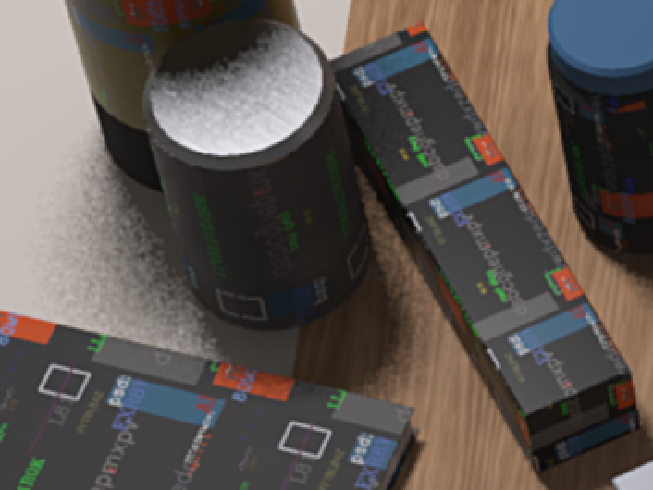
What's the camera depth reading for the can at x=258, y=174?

2.07 m.

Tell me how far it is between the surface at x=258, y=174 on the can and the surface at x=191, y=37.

0.07 m.

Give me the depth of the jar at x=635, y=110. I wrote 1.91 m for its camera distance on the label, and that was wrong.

2.07 m.

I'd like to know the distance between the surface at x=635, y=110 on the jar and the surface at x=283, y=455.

0.19 m.

